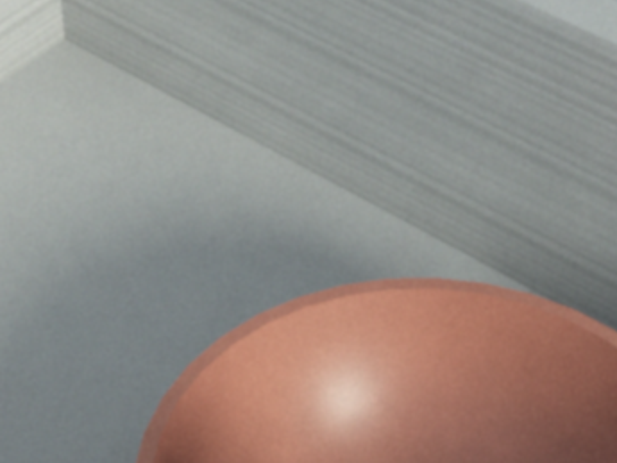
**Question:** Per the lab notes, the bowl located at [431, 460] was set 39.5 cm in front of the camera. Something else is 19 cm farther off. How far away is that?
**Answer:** 58.5 cm

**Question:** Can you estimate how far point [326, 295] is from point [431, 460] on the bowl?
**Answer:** around 3.9 cm

